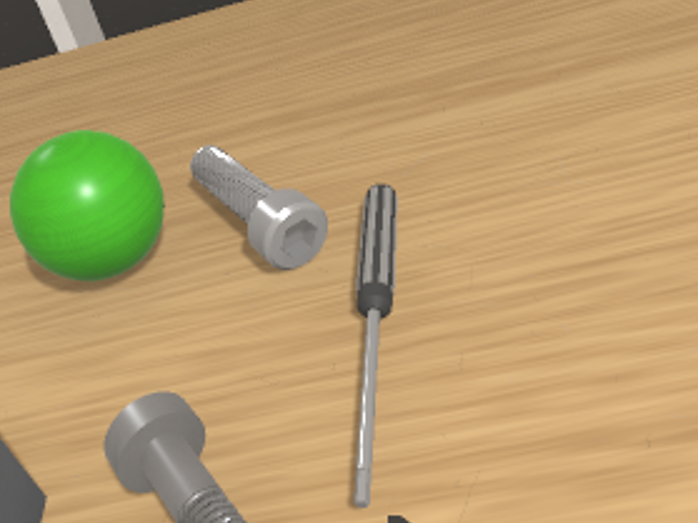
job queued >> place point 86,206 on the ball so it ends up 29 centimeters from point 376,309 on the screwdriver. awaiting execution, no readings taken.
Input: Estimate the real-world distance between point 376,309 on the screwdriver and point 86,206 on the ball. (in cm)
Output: 11.9cm.
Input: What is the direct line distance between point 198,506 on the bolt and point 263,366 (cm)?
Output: 7cm.
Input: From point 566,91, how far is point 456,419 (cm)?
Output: 20.2cm.
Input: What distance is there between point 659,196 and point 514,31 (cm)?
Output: 17.1cm.
